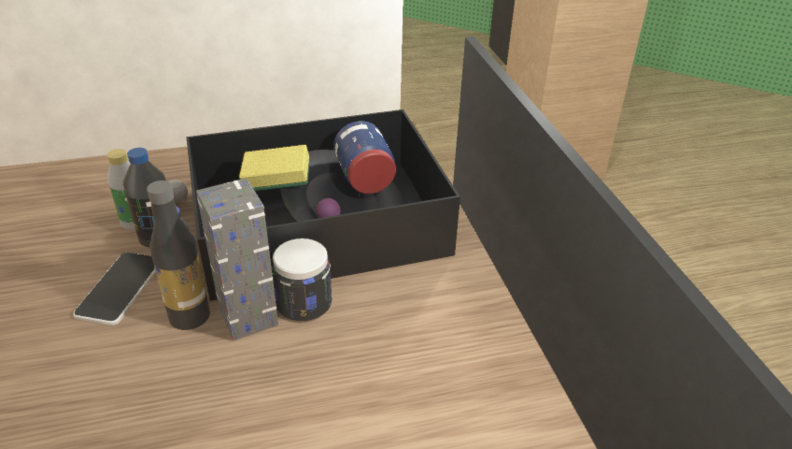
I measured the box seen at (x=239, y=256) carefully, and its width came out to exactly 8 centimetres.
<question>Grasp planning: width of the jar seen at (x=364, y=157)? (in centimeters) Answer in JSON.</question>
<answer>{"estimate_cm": 9}</answer>
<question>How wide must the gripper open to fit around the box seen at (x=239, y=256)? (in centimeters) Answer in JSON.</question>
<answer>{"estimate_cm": 8}</answer>
